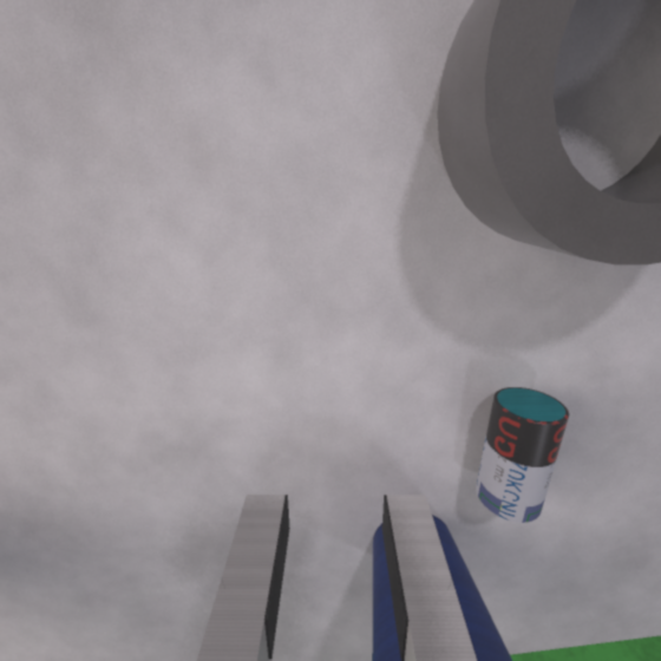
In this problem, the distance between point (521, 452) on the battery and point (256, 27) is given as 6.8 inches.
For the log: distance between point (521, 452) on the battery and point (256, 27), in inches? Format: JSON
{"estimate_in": 6.8}

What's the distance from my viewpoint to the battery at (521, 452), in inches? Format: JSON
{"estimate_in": 5.4}

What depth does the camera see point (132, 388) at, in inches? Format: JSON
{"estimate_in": 6.1}

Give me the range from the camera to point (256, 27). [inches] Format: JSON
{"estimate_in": 4.3}

